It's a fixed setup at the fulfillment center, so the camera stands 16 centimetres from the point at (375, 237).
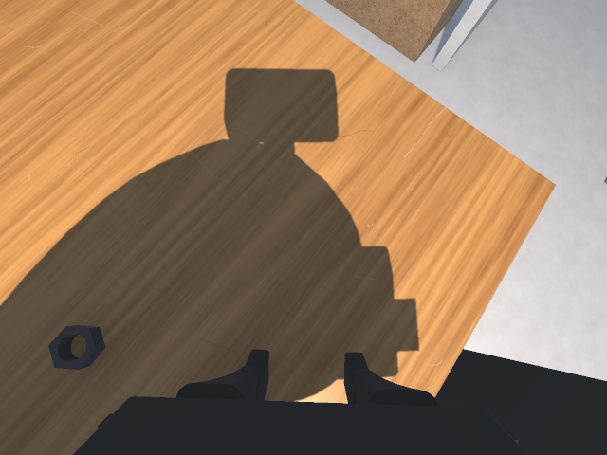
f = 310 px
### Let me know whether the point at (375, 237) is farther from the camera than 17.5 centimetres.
no

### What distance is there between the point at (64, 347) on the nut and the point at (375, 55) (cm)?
130.3

